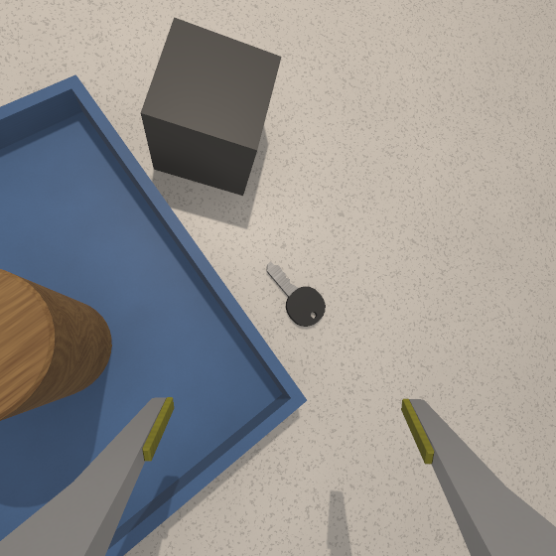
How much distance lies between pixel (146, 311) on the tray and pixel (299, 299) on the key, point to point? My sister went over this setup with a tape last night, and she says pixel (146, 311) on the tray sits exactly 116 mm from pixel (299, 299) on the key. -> 116 mm
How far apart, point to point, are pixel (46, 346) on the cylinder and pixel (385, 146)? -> 314 mm
